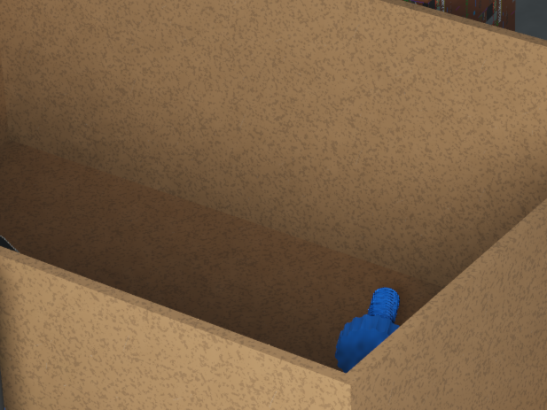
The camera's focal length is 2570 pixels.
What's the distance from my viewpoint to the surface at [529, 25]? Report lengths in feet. Maybe 12.5 ft.
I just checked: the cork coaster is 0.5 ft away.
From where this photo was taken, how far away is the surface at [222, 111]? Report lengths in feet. The camera is 6.2 ft from the surface at [222, 111].
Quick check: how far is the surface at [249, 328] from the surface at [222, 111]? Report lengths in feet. Roughly 0.6 ft in a straight line.
